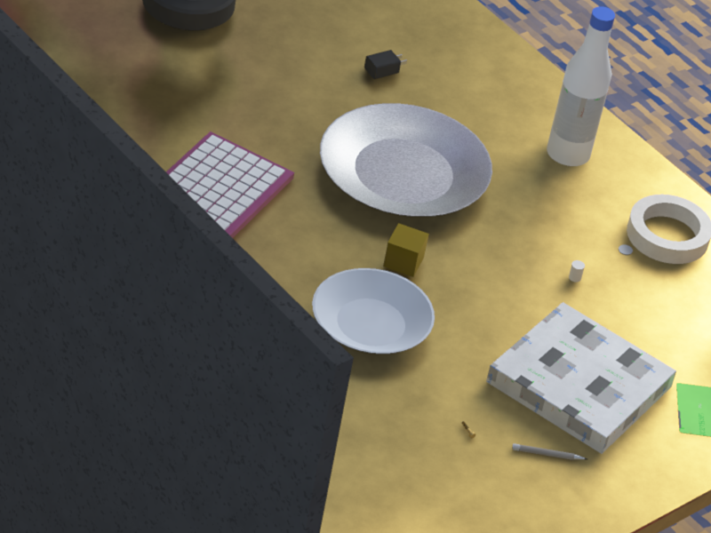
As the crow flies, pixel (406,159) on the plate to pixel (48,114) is 0.9 meters.
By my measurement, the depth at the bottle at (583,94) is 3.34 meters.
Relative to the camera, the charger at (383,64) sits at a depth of 3.49 meters.
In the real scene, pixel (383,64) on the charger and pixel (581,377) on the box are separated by 0.63 meters, point to point.
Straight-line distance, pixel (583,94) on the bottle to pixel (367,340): 0.48 meters.
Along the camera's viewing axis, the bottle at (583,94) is 3.34 meters out.
